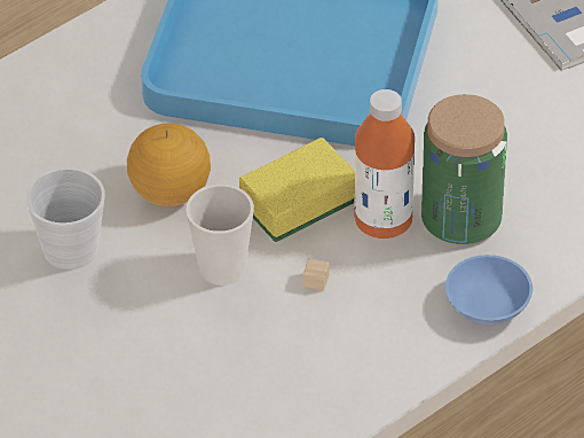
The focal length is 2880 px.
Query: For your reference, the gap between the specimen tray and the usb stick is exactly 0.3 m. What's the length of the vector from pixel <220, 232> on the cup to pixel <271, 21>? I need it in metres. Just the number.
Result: 0.39
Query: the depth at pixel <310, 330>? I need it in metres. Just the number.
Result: 2.77
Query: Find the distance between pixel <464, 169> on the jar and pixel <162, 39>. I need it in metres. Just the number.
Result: 0.42
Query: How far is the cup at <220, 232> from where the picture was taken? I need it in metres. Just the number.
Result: 2.75
